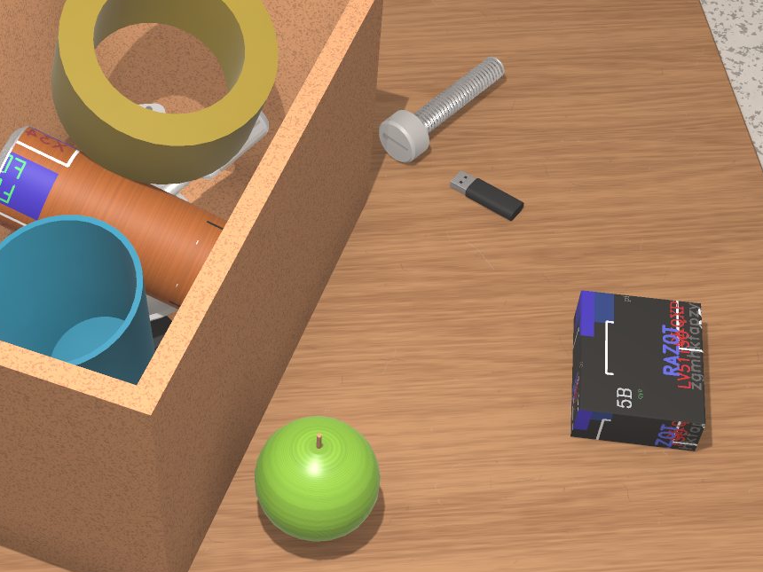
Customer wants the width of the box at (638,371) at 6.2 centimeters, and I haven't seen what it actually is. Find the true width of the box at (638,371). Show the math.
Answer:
Depth ≈ 81.3 cm
Opposite edges: (572, 363), (703, 377)
Apparent span = √((703 - 572)² + (377 - 363)²) = 132 px
Focal length ≈ 1500 px
True span = depth × apparent span / focal length = 81.3 × 132 / 1500 = 7.2 cm
